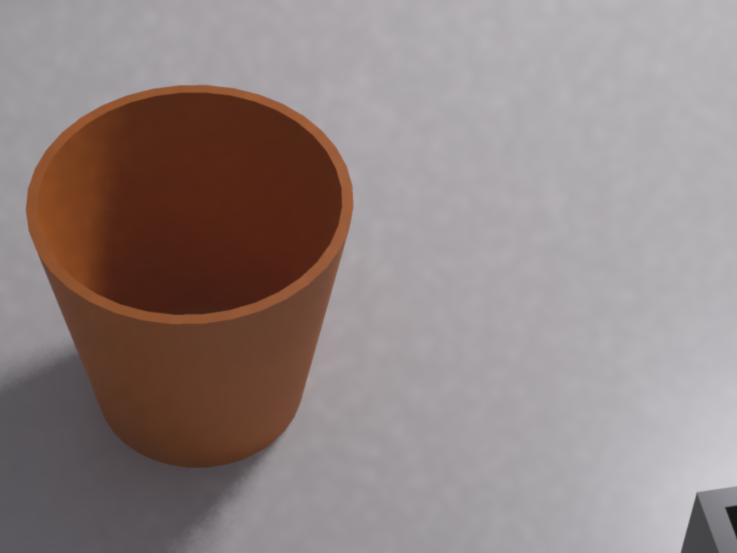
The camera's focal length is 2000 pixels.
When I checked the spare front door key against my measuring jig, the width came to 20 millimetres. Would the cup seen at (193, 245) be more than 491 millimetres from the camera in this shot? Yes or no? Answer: Yes.
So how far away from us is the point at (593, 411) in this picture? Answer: Its depth is about 584 millimetres.
